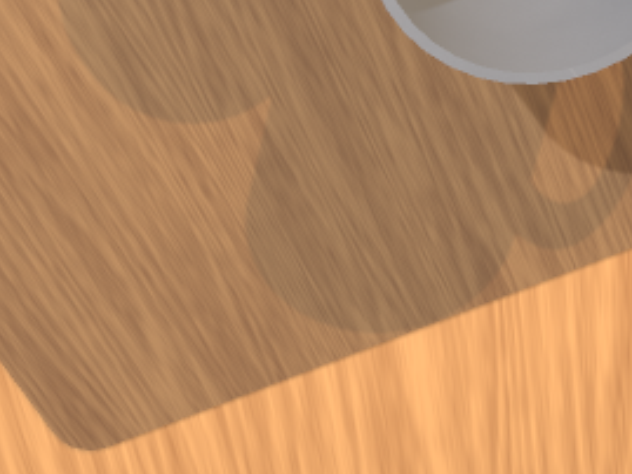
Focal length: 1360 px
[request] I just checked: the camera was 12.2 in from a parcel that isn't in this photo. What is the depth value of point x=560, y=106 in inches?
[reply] 17.7 in.
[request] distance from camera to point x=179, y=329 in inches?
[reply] 19.4 in.
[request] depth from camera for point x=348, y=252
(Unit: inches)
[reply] 18.8 in.
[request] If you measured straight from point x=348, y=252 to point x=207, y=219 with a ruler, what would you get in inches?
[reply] 2 in.
